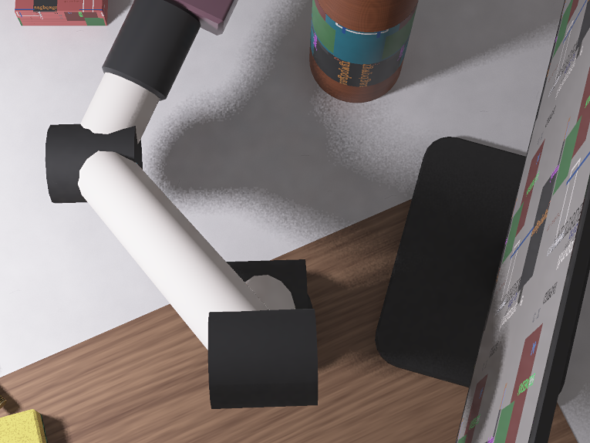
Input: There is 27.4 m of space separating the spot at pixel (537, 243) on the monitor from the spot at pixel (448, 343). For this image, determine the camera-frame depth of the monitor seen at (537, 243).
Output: 79.5 cm.
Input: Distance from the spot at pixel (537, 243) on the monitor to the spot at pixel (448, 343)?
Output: That 27.4 m doesn't fit this picture. I'd estimate 27.4 cm.
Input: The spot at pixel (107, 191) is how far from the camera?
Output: 92.5 cm.
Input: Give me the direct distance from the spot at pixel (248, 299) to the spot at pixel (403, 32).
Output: 31.1 cm.
